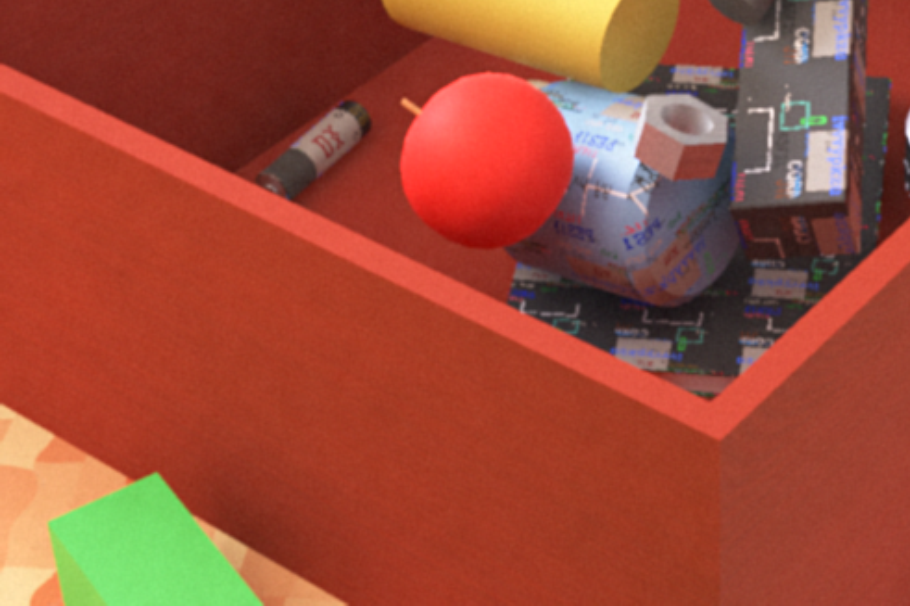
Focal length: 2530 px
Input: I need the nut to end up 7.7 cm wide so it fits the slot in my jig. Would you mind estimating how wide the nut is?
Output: 3.3 cm
